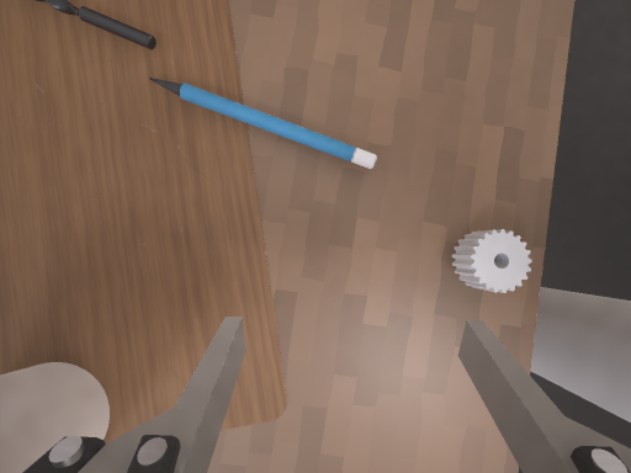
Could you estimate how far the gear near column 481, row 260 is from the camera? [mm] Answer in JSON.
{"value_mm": 165}
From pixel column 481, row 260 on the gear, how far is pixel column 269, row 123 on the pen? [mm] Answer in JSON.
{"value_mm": 140}
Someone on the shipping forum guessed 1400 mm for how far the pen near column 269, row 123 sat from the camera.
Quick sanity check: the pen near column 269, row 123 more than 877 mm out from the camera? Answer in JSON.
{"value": false}
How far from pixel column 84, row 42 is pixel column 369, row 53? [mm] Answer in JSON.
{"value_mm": 168}
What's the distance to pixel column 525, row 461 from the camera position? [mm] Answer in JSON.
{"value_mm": 63}
